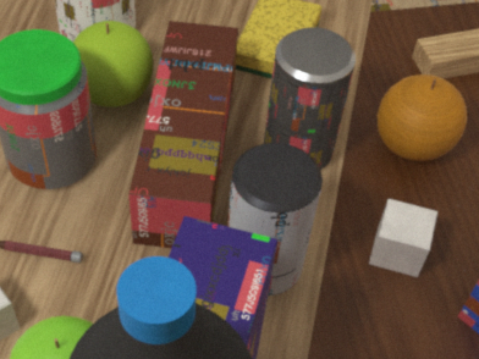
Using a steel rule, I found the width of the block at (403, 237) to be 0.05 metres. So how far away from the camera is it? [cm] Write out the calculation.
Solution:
Real span ≈ 5.0 cm (your figure)
Endpoints: (378, 231), (430, 245)
Span in the image = √((430 − 378)² + (245 − 231)²) = 54 px
Focal length ≈ 790 px
Depth = focal length × real span / span in the image = 790 × 5.0 / 54 = 73.1 cm
